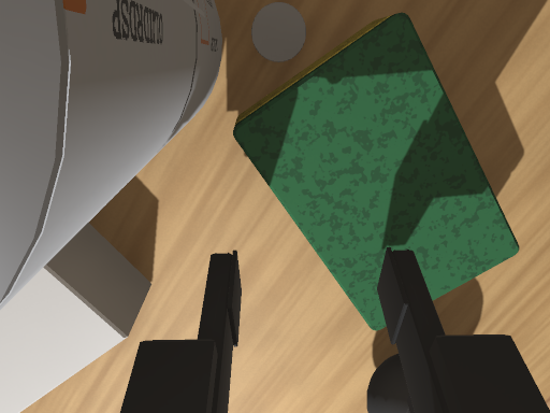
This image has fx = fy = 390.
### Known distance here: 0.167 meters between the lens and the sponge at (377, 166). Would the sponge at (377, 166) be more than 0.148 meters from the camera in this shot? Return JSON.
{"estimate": true}

